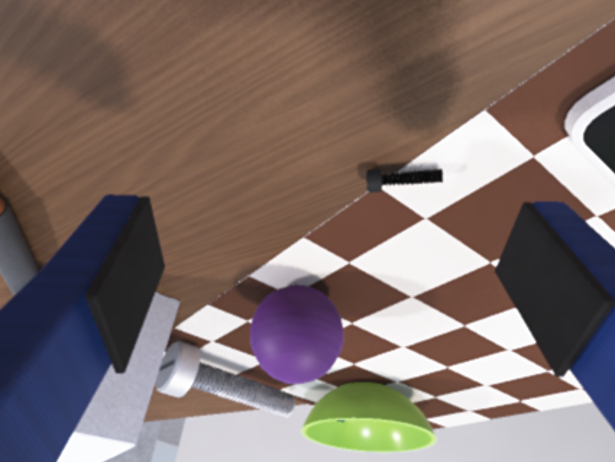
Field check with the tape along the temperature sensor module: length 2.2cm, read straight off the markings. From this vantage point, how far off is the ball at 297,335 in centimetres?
around 16.6cm
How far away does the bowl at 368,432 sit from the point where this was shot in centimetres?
around 33cm
